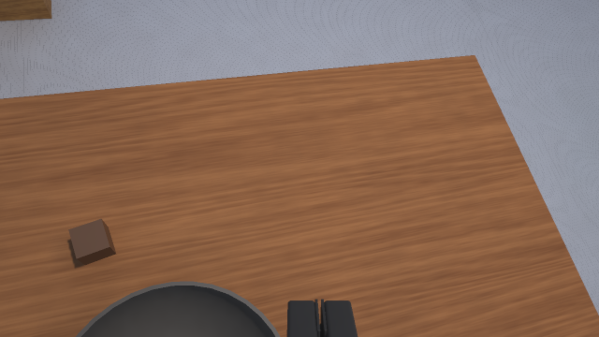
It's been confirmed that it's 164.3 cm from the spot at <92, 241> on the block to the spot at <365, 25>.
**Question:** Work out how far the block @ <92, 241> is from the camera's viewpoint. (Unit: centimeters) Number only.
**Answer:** 34.2

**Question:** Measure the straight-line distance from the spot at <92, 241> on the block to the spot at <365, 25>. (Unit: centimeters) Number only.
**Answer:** 164.3

